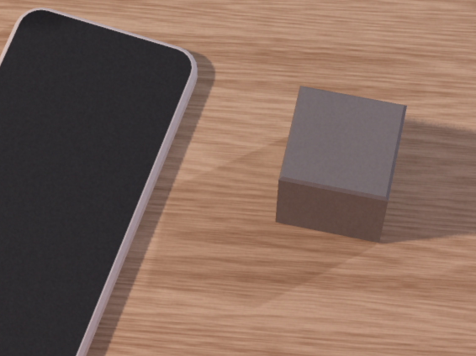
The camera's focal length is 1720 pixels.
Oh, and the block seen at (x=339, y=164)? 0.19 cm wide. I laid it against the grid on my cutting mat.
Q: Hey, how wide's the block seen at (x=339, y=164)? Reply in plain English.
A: That 0.19 cm doesn't fit this picture. I'd estimate 3.7 cm.
